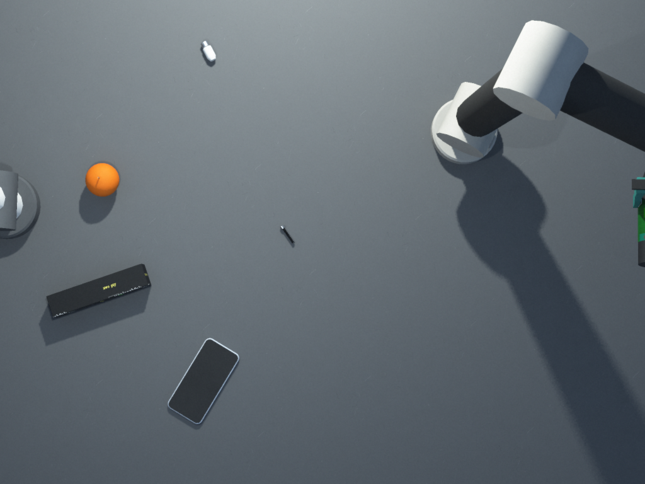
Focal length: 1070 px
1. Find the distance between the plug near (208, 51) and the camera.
7.1 feet.
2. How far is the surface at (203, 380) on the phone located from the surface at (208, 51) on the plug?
2.2 feet.
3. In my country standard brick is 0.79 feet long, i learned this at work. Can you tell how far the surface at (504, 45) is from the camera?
7.1 feet.
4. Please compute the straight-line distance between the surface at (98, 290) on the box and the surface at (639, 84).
3.8 feet.
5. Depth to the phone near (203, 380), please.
7 feet.
